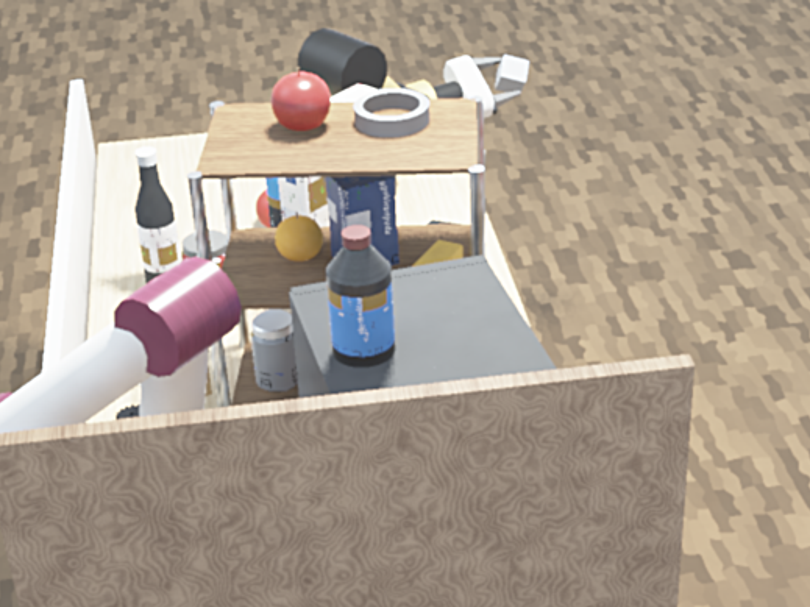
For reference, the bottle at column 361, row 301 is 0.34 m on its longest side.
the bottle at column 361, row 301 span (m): 0.34
